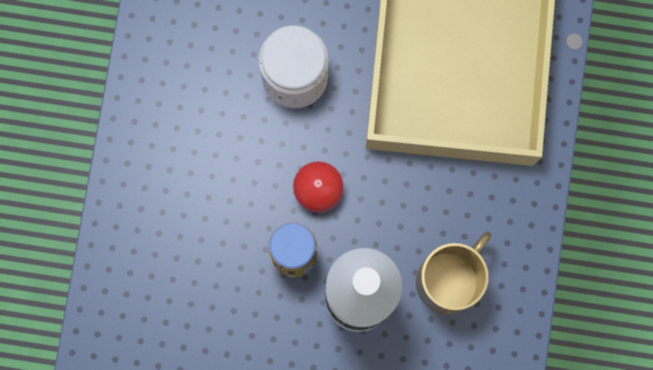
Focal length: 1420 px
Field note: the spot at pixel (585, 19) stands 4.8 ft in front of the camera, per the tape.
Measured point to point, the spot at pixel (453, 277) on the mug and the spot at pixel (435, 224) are 0.2 ft apart.
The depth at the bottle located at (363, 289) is 3.9 ft.
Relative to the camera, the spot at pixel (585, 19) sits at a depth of 4.8 ft.
